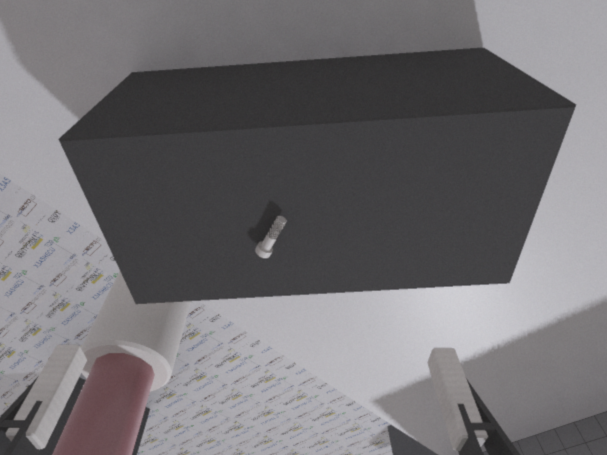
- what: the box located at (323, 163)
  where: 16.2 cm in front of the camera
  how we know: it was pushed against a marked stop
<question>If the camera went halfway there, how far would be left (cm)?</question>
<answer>8.1</answer>
